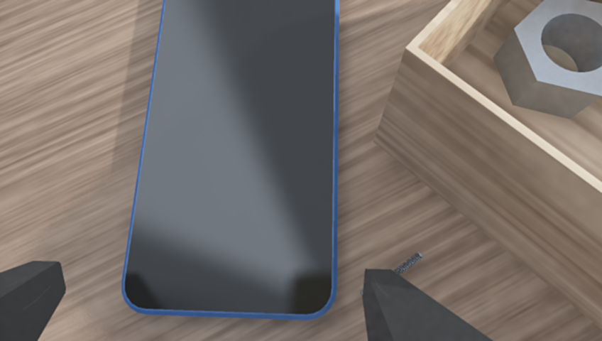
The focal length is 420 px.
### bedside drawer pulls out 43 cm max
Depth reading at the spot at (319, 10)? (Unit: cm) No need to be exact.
about 18 cm

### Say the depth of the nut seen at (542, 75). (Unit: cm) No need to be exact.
about 15 cm

